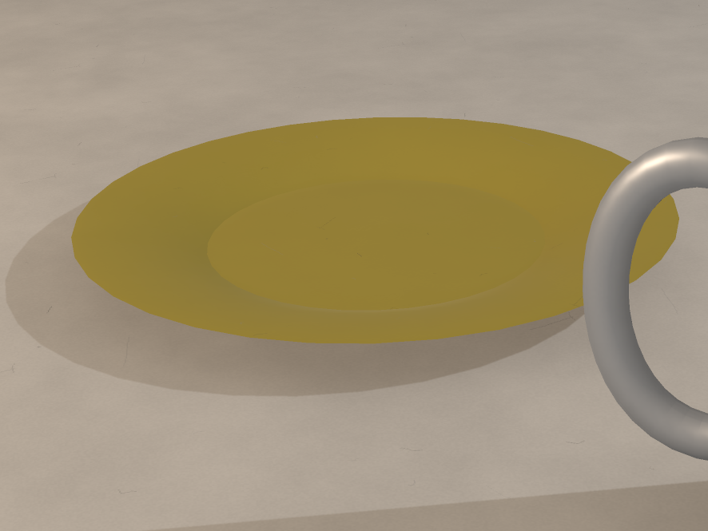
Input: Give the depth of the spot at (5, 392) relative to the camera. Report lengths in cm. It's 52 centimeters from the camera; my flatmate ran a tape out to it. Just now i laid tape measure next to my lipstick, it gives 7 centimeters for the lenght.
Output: 52
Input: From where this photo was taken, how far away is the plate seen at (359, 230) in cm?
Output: 63.6
